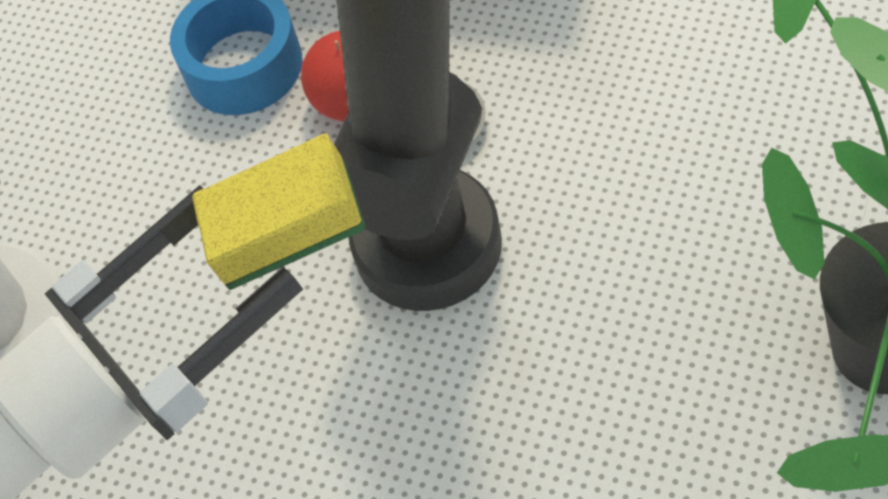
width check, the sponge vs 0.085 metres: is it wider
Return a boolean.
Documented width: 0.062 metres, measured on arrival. False
